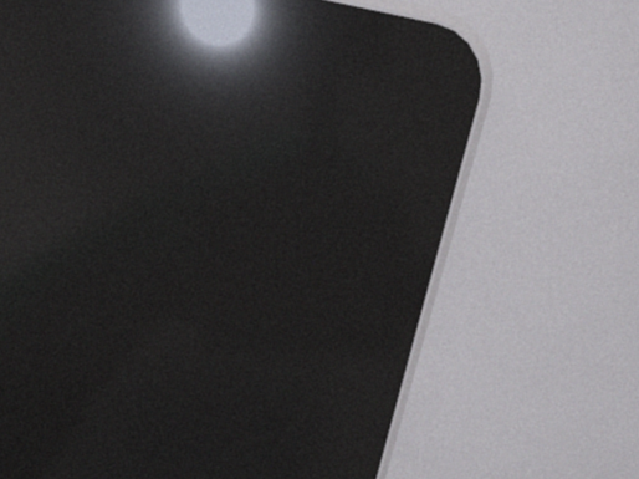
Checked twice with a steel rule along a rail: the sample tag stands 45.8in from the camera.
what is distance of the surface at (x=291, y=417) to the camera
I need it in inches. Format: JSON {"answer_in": 4}
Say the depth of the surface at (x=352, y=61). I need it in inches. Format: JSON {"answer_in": 3.3}
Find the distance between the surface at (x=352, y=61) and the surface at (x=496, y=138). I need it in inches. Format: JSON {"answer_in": 1.1}
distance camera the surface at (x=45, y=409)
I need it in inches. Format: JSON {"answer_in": 4}
